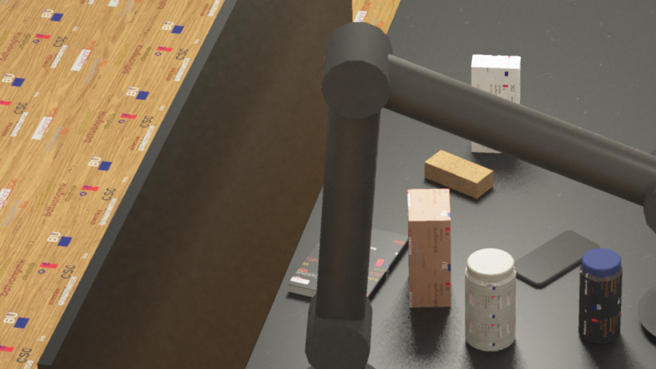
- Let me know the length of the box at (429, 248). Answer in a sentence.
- I'd put the box at (429, 248) at 19cm.
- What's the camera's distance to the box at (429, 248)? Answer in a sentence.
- The depth is 483cm.
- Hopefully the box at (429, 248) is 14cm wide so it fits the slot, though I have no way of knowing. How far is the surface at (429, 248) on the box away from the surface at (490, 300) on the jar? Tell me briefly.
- About 16cm apart.
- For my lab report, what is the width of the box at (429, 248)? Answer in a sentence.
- My estimate is 7cm.
